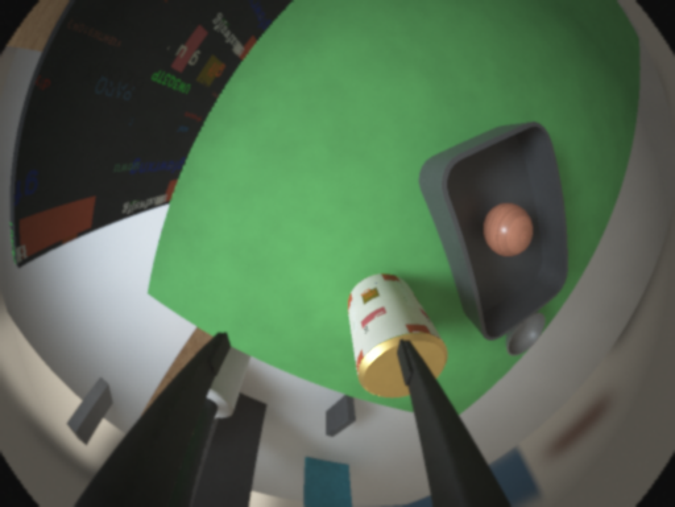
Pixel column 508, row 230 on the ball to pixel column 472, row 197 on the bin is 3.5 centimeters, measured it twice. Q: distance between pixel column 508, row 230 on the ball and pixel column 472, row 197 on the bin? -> 3.5 centimeters
